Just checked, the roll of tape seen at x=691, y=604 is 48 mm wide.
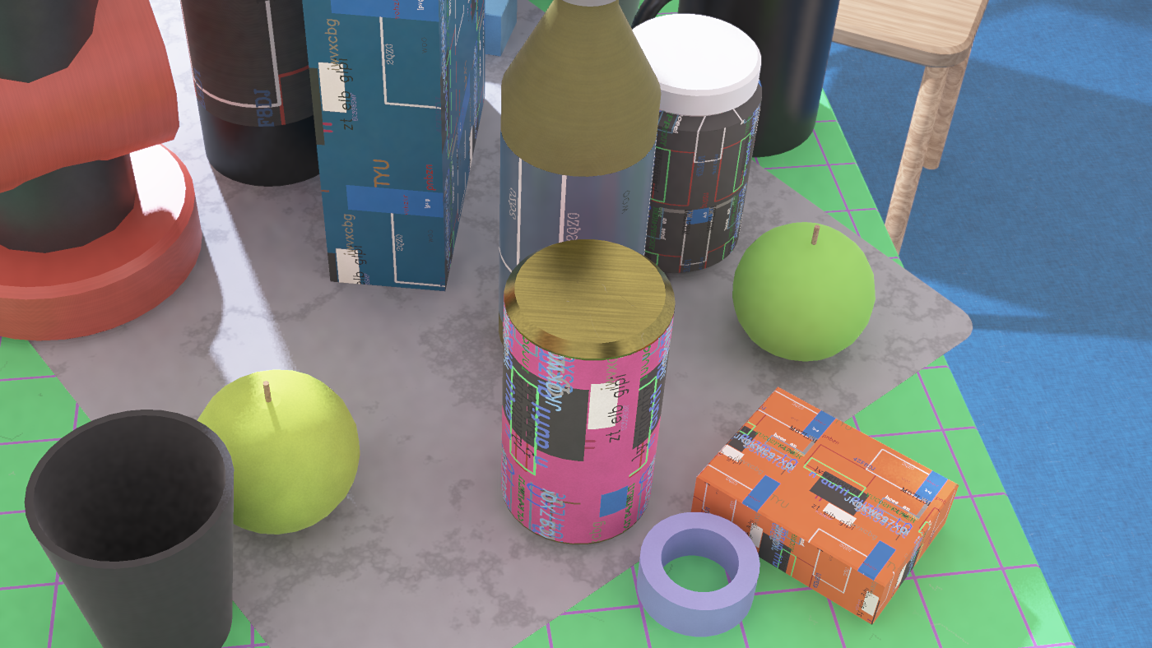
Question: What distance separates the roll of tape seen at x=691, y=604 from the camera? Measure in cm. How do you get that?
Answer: Physical size ~ 4.8 cm (given)
Edge pixels: (638, 567), (756, 581)
Size in pixels = sqrt((756 - 638)**2 + (581 - 567)**2) = 119 px
Focal length ~ 1470 px
Distance = focal length * physical size / size in pixels = 1470 * 4.8 / 119 = 59.3 cm
